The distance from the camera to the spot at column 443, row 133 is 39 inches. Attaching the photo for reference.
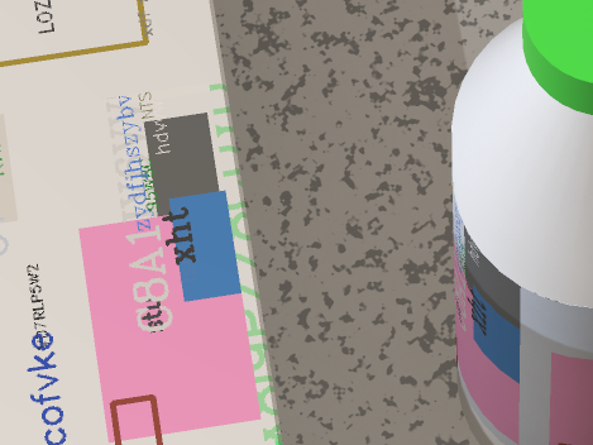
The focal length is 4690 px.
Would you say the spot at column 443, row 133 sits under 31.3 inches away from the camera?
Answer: no
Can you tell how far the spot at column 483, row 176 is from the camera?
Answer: 33.4 inches
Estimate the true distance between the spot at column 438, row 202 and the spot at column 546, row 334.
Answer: 4.3 inches
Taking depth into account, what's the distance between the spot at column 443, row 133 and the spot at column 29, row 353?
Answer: 4.7 inches
